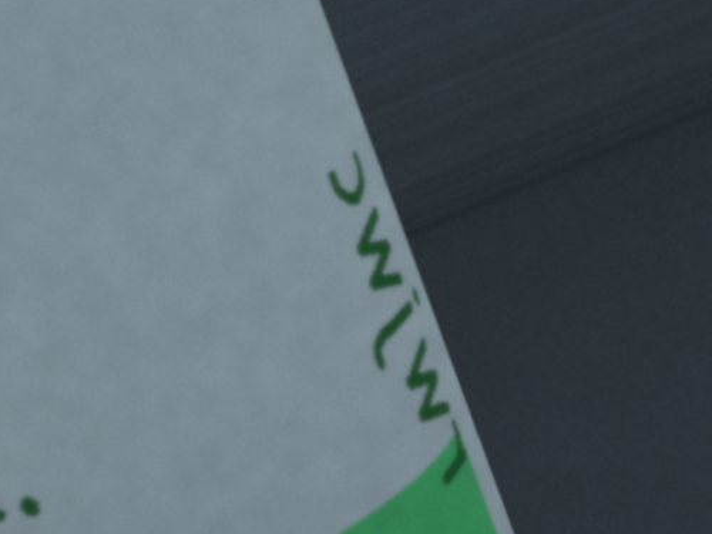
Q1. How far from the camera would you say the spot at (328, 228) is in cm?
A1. about 19.1 cm

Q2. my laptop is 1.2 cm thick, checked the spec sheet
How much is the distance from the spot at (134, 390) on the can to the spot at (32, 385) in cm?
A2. about 0.9 cm

